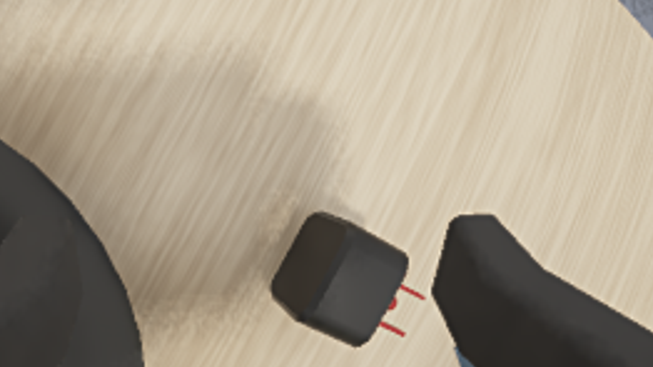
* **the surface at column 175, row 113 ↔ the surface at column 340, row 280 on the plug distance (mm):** 68
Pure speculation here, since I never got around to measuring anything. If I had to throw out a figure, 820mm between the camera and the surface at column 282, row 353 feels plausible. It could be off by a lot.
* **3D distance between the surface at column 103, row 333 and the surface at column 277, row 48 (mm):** 101
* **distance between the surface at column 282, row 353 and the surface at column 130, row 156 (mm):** 83
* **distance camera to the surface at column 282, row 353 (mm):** 186
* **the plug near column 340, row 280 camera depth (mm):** 153
